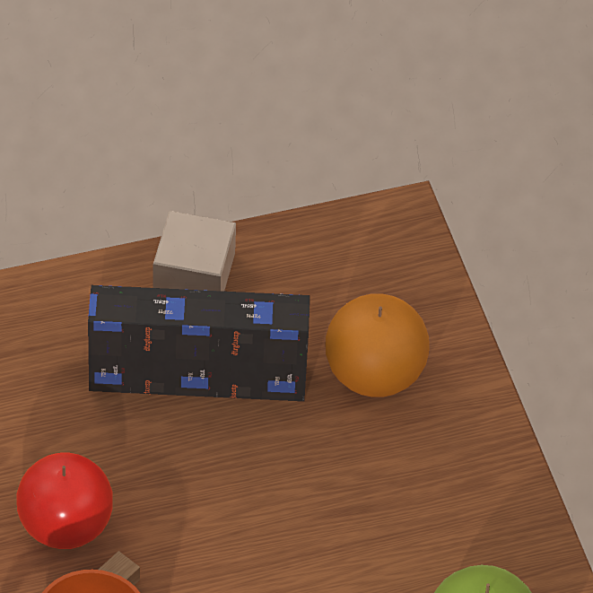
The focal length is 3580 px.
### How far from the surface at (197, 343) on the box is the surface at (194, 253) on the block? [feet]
Approximately 0.4ft.

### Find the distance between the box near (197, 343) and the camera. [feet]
Roughly 9ft from the viewpoint.

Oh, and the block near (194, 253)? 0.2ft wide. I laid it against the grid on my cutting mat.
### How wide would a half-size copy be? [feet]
It works out to 0.1ft.

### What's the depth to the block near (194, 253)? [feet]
It's 9.5ft away.

